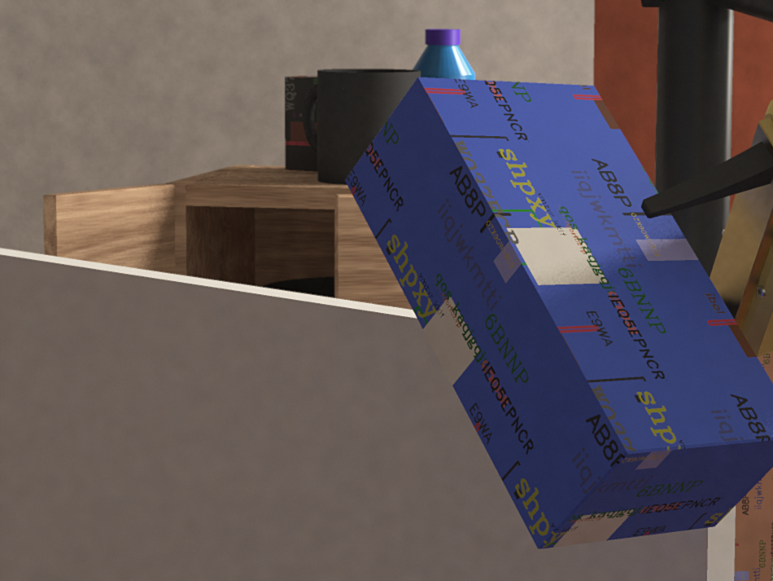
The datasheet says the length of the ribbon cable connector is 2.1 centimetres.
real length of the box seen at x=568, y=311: 20.4 centimetres
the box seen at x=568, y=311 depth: 87.6 centimetres
